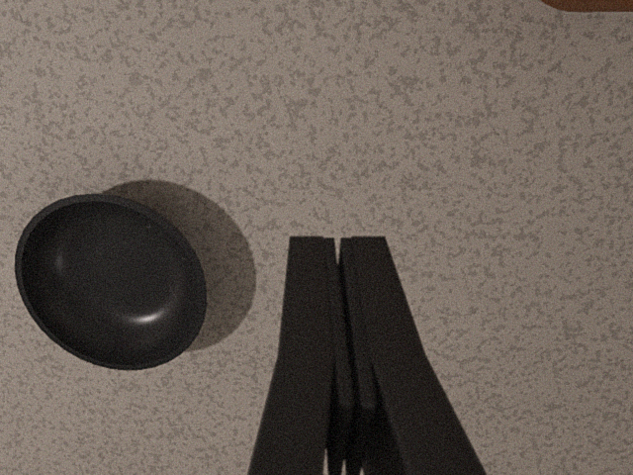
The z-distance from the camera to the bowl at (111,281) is 0.235m.
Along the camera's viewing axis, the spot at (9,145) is 0.217m out.
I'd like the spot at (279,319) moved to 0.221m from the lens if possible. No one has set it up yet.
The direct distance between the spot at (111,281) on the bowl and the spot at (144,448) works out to 0.104m.
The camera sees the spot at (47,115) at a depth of 0.211m.
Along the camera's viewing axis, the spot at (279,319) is 0.242m out.
